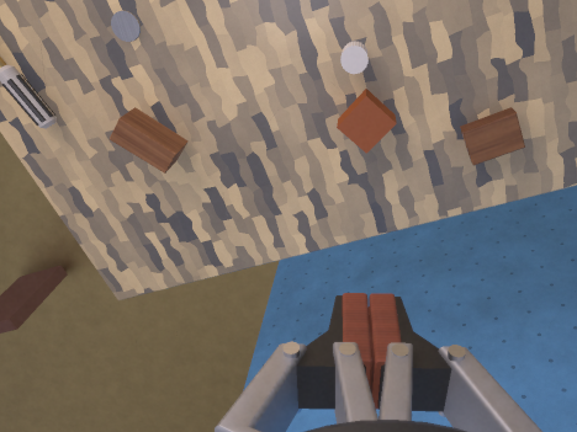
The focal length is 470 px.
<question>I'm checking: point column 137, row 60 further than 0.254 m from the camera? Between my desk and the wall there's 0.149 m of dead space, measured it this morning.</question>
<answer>yes</answer>
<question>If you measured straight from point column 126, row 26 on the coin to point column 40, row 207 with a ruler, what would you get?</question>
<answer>1.421 m</answer>
